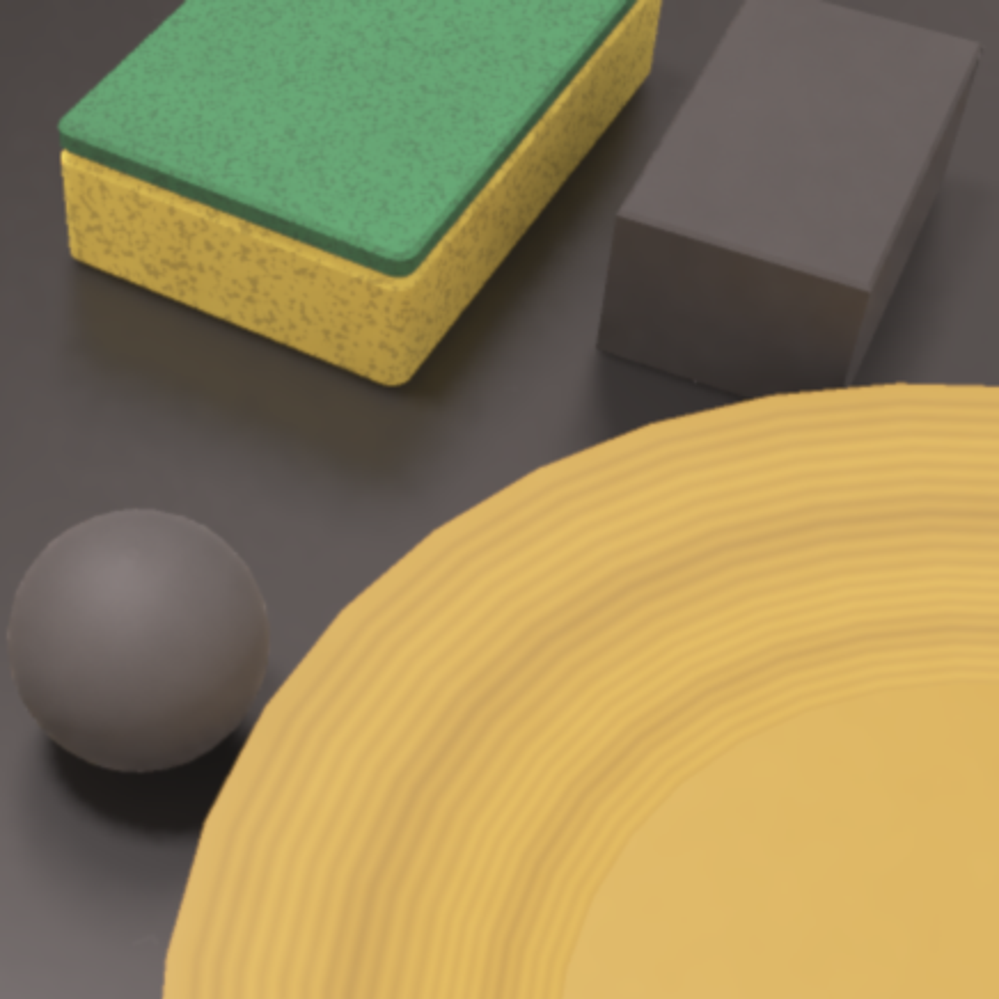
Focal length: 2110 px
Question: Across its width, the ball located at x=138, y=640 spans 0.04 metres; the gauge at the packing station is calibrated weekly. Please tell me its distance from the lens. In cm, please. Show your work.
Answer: Physical size = 4.0 cm, as given
Endpoints: (24, 582), (256, 698)
Size in the image = √((256 − 24)² + (698 − 582)²) = 259 px
Distance = focal length × physical size / size in the image = 2110 × 4.0 / 259 = 32.6 cm
